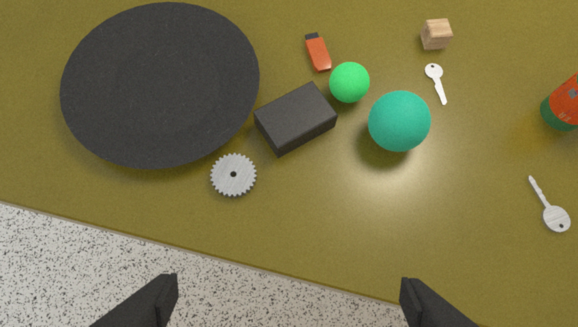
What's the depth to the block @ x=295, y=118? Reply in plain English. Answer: Approximately 14.2 in.
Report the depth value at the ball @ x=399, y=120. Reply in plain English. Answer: 13.2 in, roughly.
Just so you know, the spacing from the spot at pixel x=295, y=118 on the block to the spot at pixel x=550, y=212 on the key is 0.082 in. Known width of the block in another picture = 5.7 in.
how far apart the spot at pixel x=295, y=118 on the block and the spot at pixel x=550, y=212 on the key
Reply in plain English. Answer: It looks closer to 9.9 in, so I'd double-check that 0.082 in.
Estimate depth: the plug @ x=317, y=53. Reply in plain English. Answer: Maybe 16.2 in.
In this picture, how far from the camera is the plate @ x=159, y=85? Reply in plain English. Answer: 15.6 in or so.
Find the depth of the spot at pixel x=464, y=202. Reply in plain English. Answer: The spot at pixel x=464, y=202 sits about 14.3 in away.
